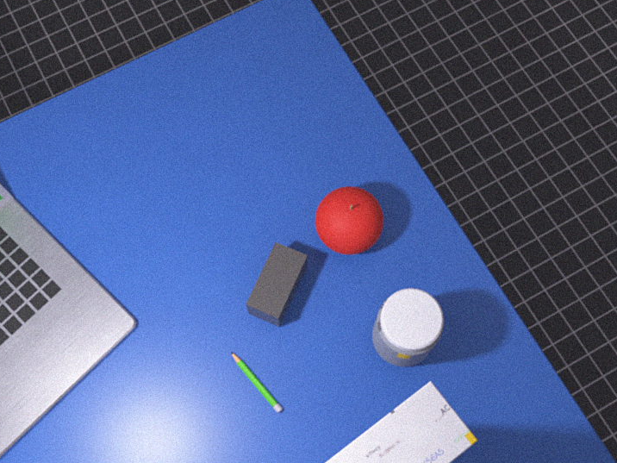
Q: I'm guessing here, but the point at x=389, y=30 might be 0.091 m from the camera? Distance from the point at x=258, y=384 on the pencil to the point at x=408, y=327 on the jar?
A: about 0.184 m
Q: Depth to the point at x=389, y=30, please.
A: about 1.836 m
